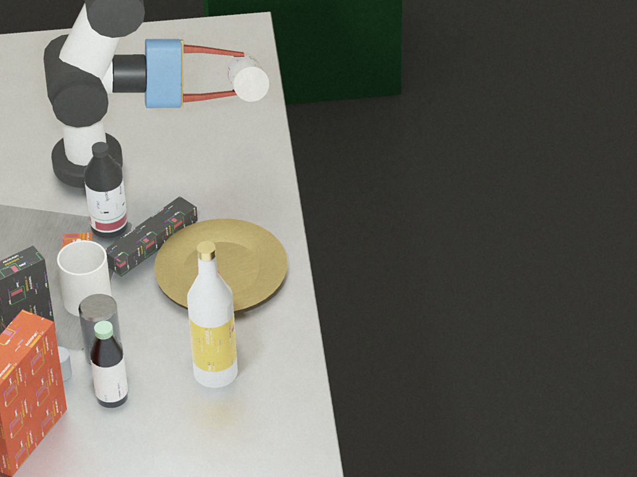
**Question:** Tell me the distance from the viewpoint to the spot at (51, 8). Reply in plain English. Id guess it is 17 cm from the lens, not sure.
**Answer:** The camera is separated from the spot at (51, 8) by 583 cm.

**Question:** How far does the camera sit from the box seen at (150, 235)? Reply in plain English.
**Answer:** The distance between the lens and the box seen at (150, 235) is 389 cm.

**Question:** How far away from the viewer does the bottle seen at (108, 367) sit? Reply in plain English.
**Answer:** The range from the camera to the bottle seen at (108, 367) is 357 cm.

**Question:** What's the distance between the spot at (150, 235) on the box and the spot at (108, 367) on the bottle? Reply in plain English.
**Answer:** From the spot at (150, 235) on the box to the spot at (108, 367) on the bottle it is 39 cm.

